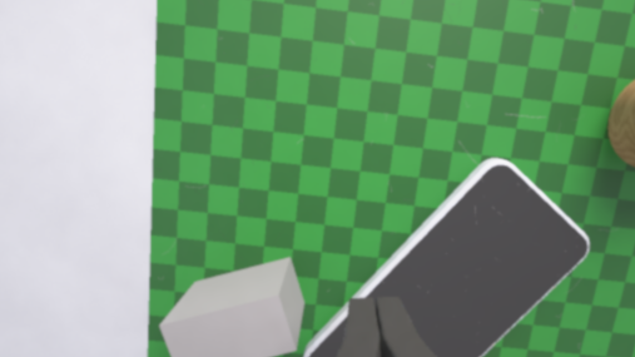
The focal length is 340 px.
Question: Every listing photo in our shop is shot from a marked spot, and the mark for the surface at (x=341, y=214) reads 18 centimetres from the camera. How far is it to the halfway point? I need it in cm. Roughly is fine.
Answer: That would be 9 centimetres.

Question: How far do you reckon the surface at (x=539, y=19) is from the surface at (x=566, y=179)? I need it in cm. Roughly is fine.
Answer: It comes to 8 centimetres.

